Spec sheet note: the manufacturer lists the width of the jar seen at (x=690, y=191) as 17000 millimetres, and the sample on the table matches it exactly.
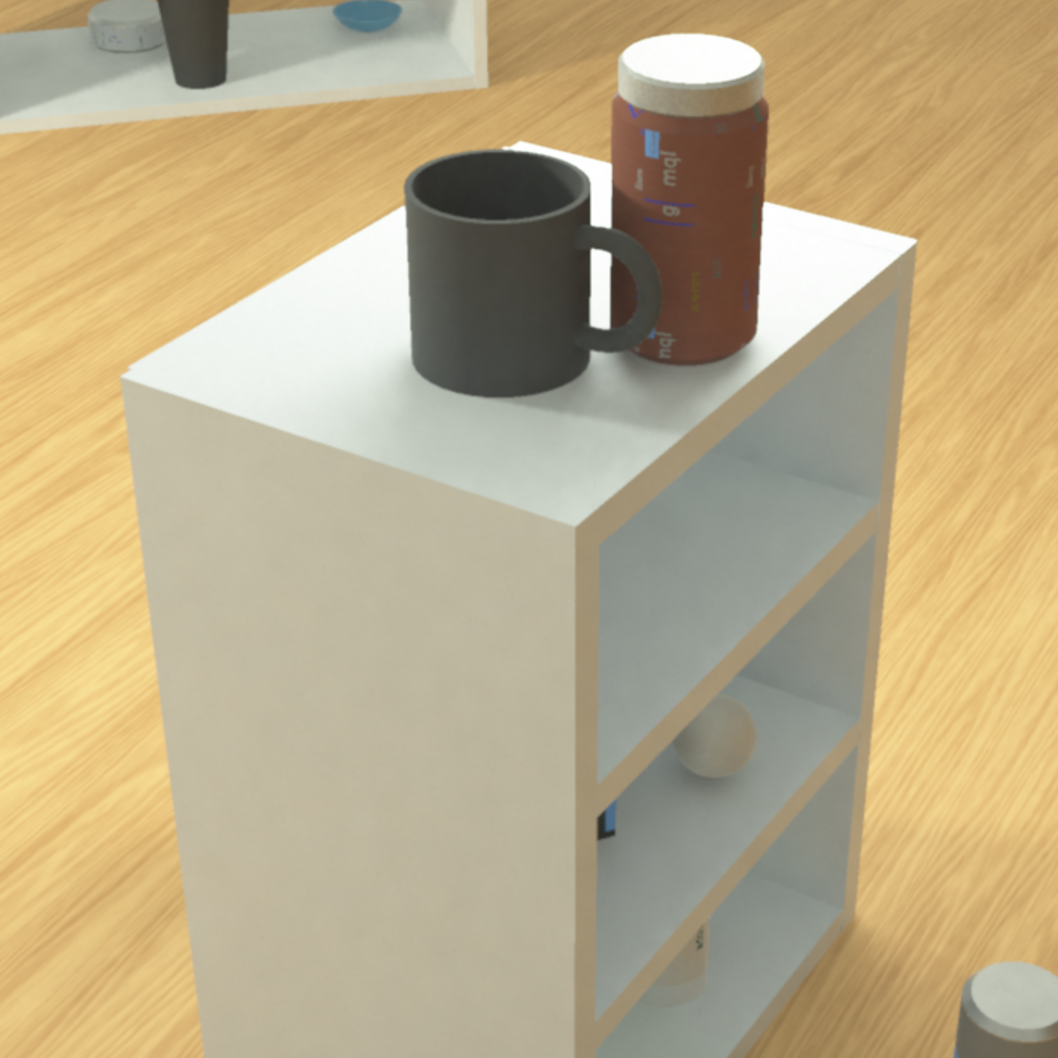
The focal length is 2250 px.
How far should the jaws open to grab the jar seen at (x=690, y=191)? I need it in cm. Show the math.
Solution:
17000 millimetres can't be right, so I'll go by the picture.
Depth ≈ 91.8 cm
Edge pixels: (611, 200), (763, 200)
Size in the image = 763 - 611 = 152 px
True size = depth * size in the image / focal length = 91.8 * 152 / 2250 = 6.2 cm
